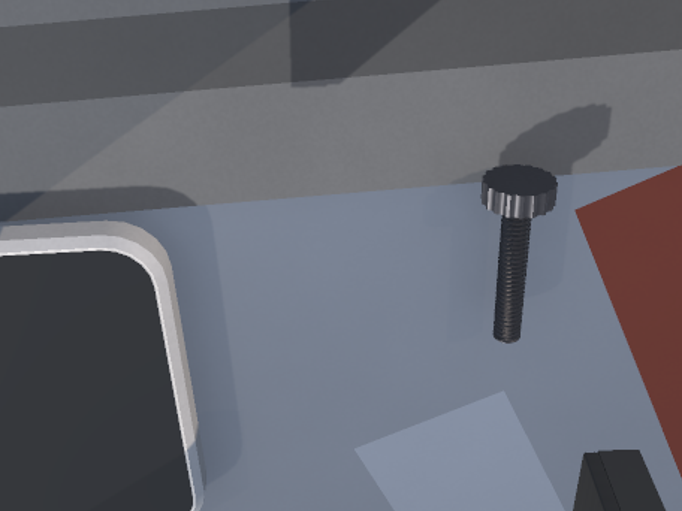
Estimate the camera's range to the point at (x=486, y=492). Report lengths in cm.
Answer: 18.6
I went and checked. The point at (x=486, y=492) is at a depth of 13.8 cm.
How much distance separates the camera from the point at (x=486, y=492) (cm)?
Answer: 13.8
